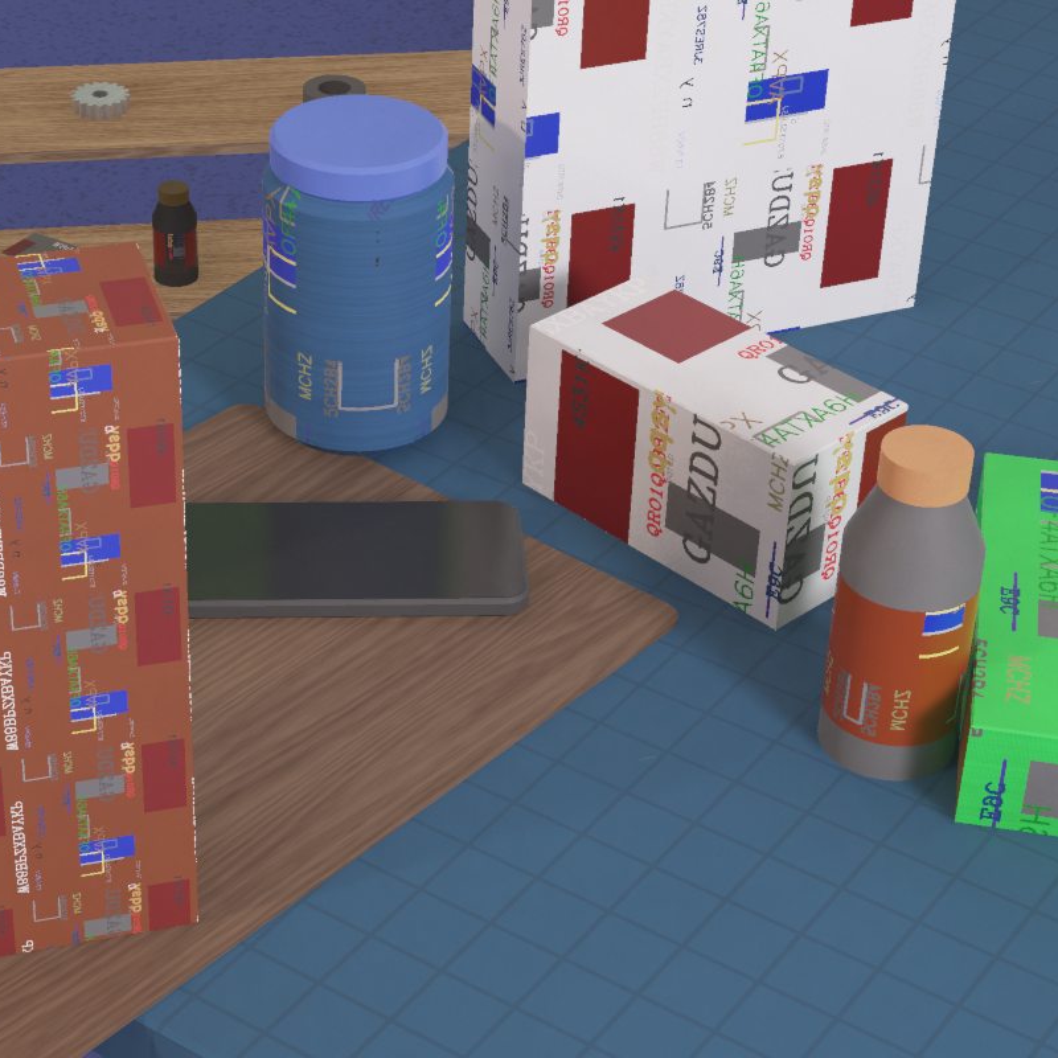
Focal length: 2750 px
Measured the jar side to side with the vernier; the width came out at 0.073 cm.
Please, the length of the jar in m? 0.142 meters
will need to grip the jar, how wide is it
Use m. Roughly 0.073 meters. The 0.073 cm figure must have the wrong number or unit.
